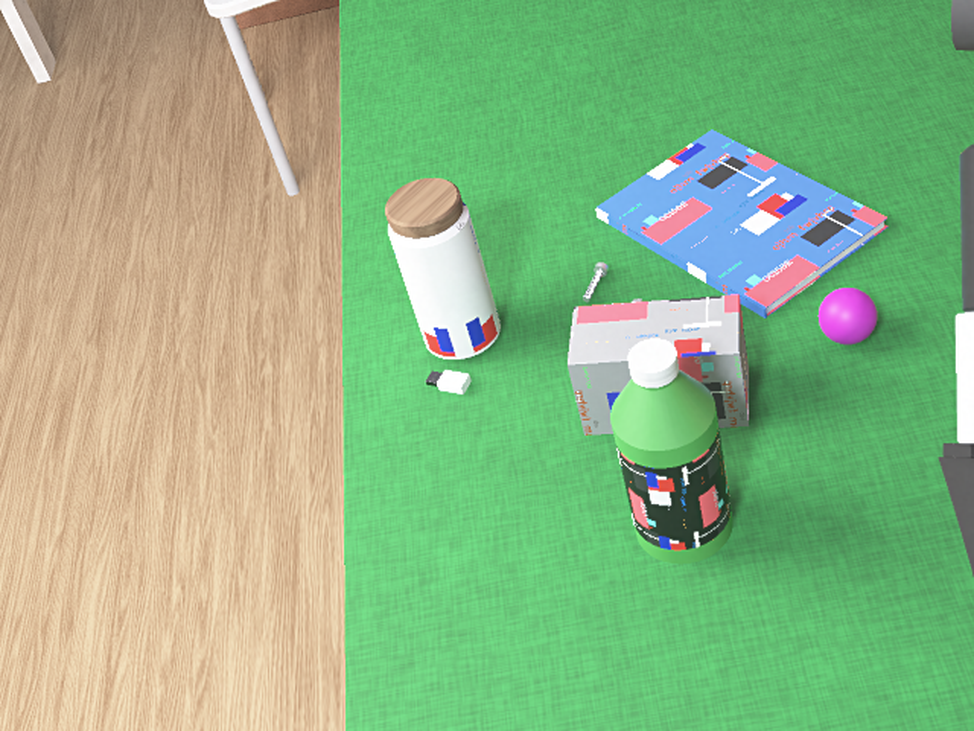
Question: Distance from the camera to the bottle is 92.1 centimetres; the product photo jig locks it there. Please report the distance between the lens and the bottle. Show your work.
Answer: Depth = 92.1 cm (from the question)
No estimate is needed, so the answer is 92.1 cm.
